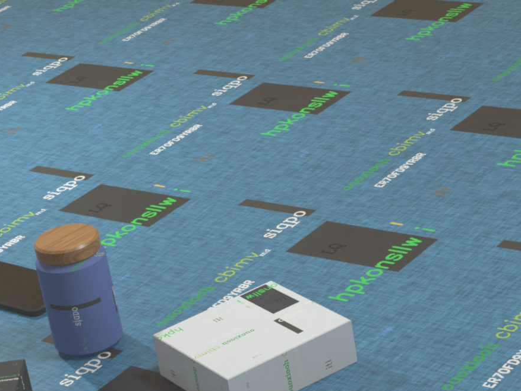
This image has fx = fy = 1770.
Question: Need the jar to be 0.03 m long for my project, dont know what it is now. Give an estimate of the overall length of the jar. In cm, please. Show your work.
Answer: Depth ≈ 161.6 cm
Endpoints: (63, 225), (91, 355)
Size in the image = √((91 - 63)² + (355 - 225)²) = 133 px
Physical size = depth · size in the image / focal length = 161.6 · 133 / 1770 = 12.1 cm
